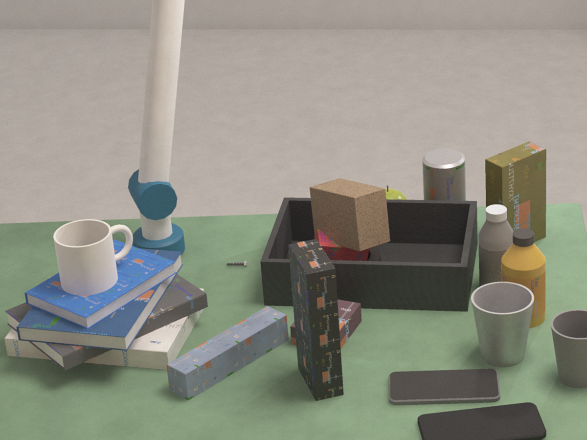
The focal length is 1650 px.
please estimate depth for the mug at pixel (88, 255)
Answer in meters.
about 2.29 meters
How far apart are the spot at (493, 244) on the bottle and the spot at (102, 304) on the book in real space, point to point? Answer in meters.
about 0.56 meters
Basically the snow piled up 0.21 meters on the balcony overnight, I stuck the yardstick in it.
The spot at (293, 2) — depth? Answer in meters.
about 5.76 meters
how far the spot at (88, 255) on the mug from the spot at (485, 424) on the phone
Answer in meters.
about 0.59 meters
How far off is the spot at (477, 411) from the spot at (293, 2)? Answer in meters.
about 3.75 meters
